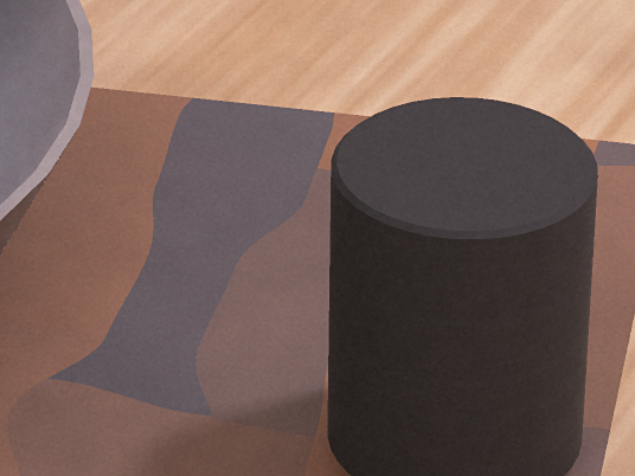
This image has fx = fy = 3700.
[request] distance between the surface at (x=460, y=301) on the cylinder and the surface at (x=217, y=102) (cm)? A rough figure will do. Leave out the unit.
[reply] 18
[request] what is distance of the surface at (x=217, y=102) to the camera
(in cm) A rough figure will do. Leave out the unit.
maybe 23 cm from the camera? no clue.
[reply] 89
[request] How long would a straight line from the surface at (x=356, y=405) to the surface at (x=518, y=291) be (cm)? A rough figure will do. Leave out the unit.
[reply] 5
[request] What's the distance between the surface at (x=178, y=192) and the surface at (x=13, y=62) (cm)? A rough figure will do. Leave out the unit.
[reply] 5
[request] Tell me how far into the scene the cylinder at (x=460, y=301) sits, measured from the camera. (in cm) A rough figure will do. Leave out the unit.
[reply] 72
